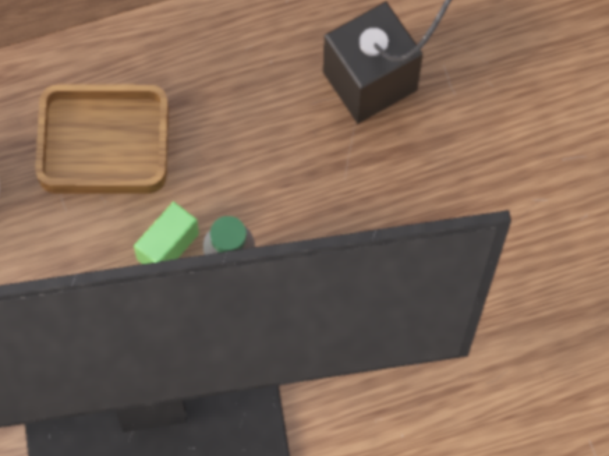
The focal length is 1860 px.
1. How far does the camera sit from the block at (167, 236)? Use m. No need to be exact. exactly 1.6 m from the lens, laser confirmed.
1.6 m
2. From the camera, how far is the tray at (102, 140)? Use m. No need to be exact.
1.7 m
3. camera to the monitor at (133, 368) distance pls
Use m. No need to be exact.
1.4 m
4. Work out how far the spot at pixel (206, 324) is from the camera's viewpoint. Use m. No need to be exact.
1.3 m
